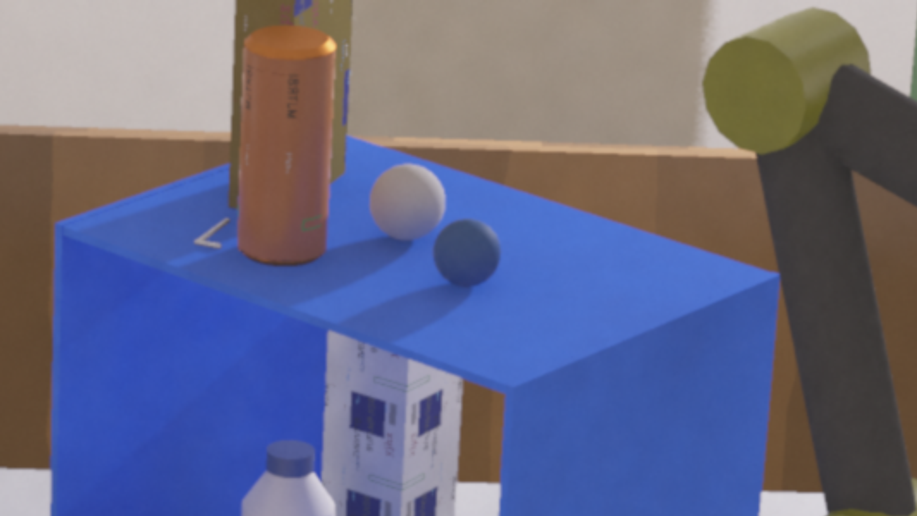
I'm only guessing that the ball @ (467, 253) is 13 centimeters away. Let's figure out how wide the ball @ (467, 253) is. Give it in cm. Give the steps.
Distance from the camera ≈ 263.3 cm
Endpoints: (434, 252), (499, 252)
Apparent span = 499 - 434 = 65 px
Focal length ≈ 4550 px
True span = distance from the camera * apparent span / focal length = 263.3 * 65 / 4550 = 3.8 cm
